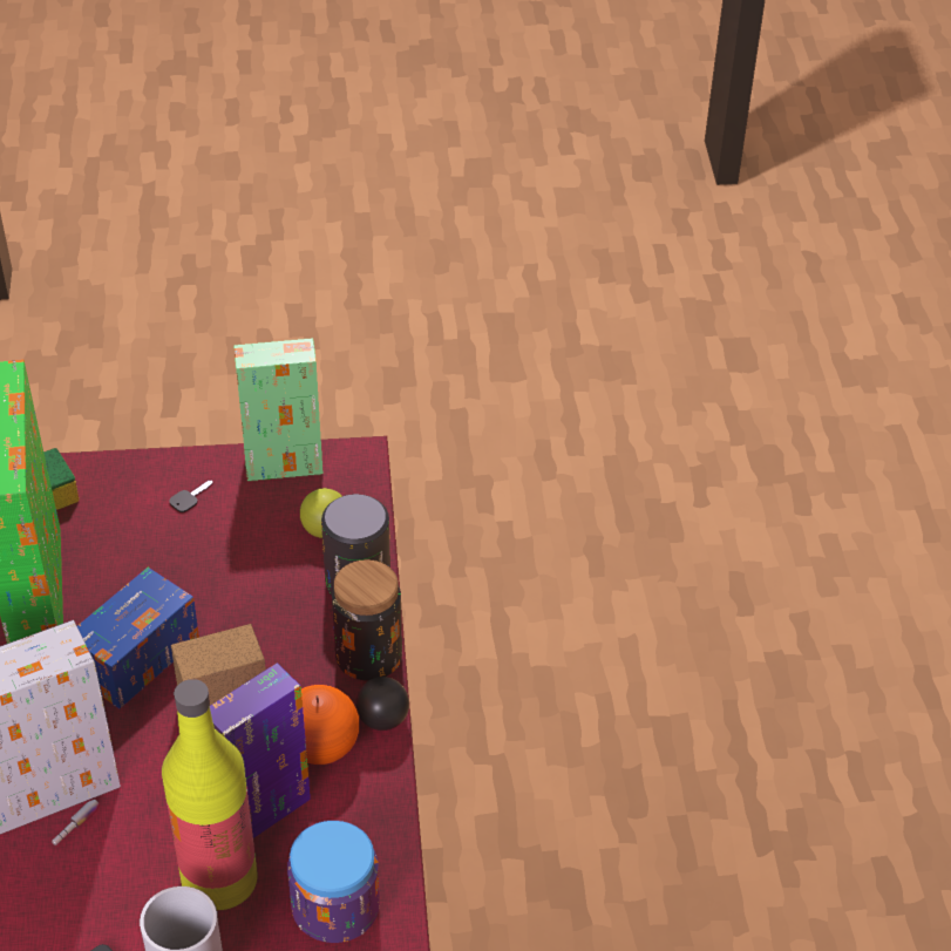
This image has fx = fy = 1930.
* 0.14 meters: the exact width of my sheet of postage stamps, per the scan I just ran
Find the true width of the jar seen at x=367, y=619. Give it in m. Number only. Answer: 0.07
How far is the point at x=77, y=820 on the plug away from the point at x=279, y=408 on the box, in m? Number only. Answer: 0.54
